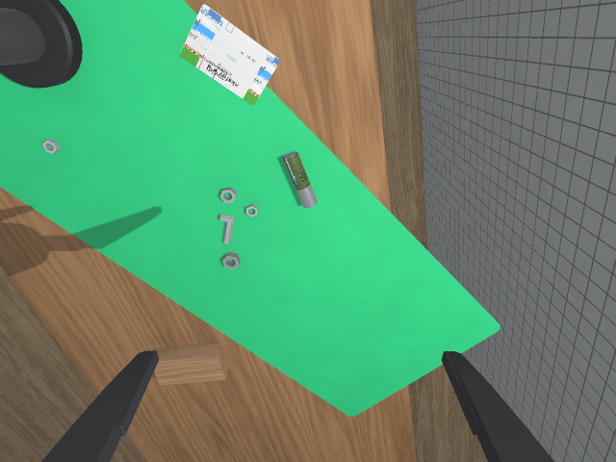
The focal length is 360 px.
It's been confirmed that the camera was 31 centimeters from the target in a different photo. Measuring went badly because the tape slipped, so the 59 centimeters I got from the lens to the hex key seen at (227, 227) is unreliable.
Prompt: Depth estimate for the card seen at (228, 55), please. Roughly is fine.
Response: approximately 35 centimeters

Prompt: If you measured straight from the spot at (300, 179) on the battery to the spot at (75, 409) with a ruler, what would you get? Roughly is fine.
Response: approximately 240 centimeters

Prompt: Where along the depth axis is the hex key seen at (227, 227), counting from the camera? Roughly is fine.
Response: approximately 44 centimeters

